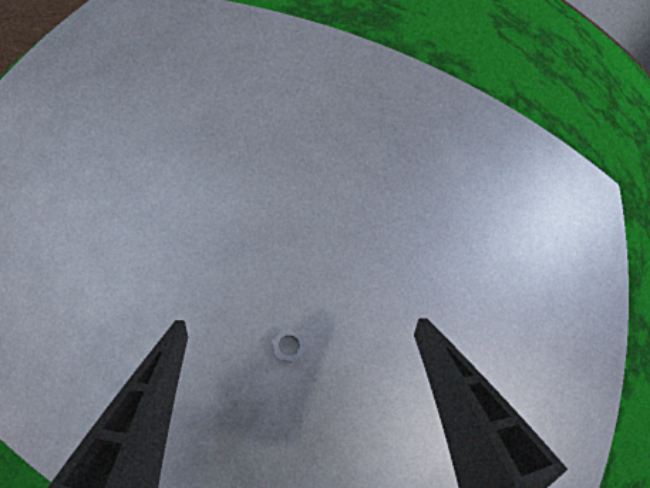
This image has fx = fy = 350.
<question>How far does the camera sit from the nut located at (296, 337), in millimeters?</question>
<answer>Around 175 mm</answer>
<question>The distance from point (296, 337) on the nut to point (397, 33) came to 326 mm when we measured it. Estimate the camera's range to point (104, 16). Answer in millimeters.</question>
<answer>Around 275 mm</answer>
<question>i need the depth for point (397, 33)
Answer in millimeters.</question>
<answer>Around 323 mm</answer>
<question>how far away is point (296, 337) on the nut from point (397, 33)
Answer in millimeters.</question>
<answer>326 mm</answer>
